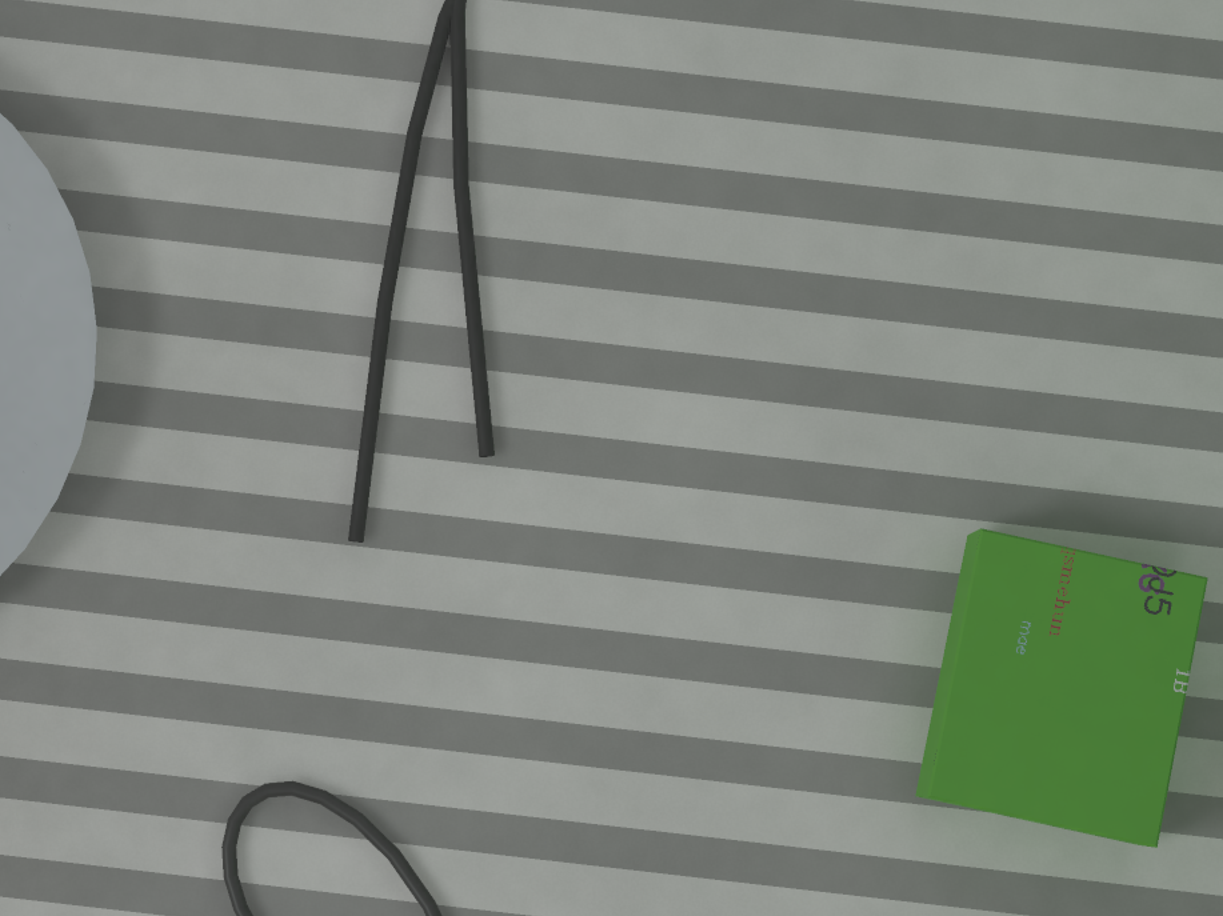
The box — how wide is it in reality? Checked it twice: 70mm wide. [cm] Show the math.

Physical span = 7.0 cm, as given
There's nothing to calculate: the width is 7.0 cm.
